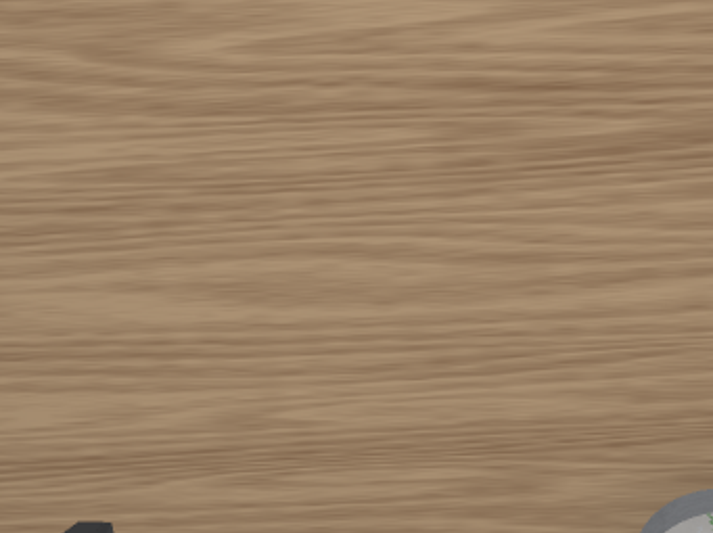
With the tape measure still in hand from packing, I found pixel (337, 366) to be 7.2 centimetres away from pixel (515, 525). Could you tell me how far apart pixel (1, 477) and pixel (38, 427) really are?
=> I get 2.3 centimetres.
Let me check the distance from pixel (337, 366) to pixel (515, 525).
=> From what you told me, 7.2 centimetres.
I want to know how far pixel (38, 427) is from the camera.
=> Depth: 30.1 centimetres.
